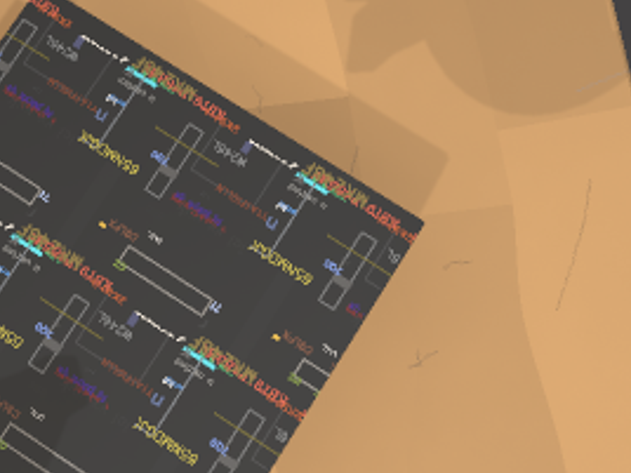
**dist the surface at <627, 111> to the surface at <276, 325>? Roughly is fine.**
5 inches

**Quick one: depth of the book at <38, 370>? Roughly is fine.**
8 inches

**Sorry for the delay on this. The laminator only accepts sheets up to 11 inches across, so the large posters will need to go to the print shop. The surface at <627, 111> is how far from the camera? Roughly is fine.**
10 inches

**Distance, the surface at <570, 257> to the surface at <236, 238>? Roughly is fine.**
4 inches

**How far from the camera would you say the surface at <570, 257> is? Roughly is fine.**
9 inches

